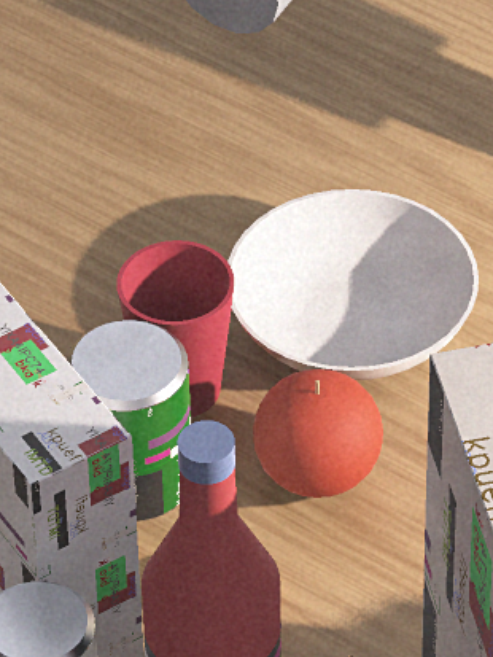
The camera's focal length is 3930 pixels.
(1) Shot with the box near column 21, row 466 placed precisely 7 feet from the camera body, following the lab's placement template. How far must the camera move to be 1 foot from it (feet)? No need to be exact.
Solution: 6 feet.
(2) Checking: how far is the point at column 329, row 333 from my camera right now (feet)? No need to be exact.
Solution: Approximately 8 feet.
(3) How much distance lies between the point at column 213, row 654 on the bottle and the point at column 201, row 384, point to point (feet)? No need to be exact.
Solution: Approximately 1 foot.
